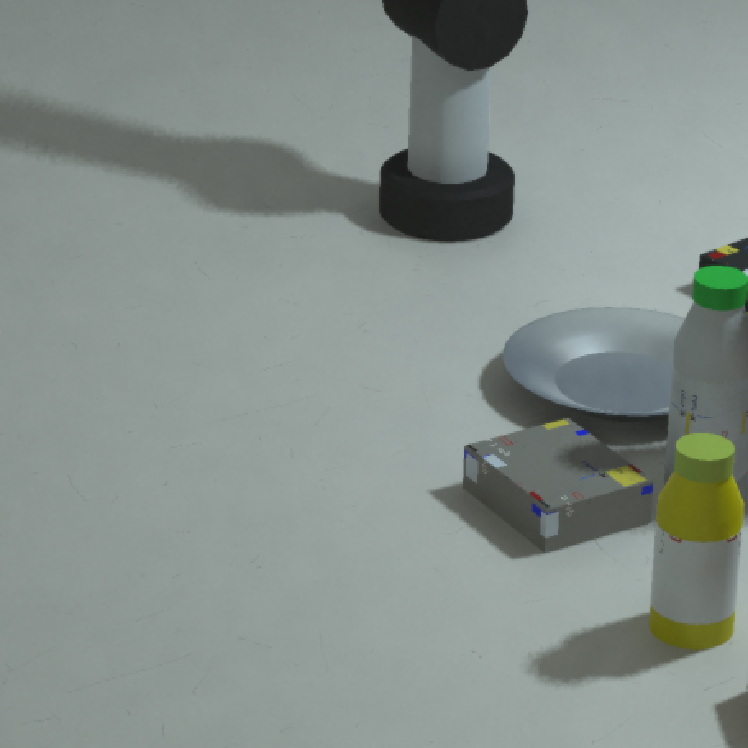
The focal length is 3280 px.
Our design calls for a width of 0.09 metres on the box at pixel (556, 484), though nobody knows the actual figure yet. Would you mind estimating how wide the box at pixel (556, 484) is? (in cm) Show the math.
Depth: about 181.7 cm
Endpoints: (484, 504), (632, 465)
Apparent size = sqrt((632 - 484)^2 + (504 - 465)^2) = 153 px
True size = depth * apparent size / focal length = 181.7 * 153 / 3280 = 8.5 cm
